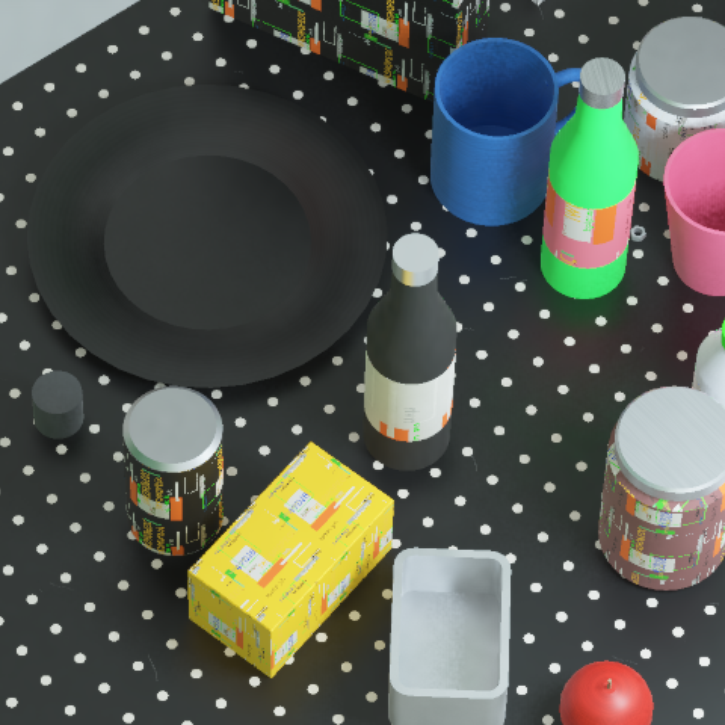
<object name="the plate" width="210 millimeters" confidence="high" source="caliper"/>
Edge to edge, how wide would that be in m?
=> 0.21m
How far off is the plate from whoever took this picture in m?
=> 2.9m
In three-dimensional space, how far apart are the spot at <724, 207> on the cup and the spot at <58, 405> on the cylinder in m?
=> 0.41m
